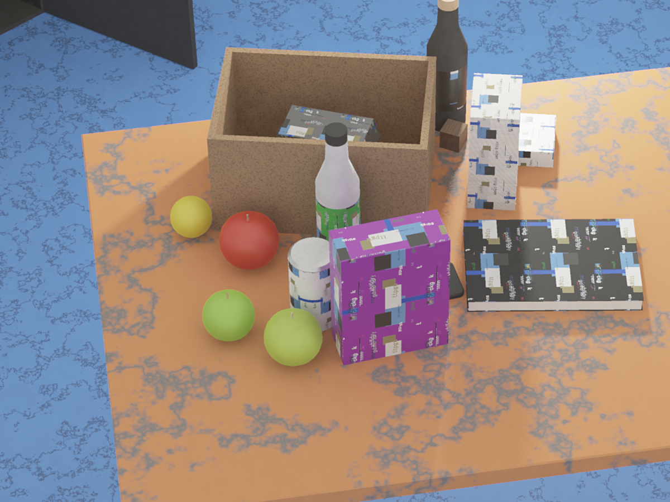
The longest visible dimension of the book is 0.24 meters.
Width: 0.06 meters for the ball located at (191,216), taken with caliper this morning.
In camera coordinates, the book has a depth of 3.12 meters.
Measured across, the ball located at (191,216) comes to 0.06 meters.
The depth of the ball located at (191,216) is 3.16 meters.
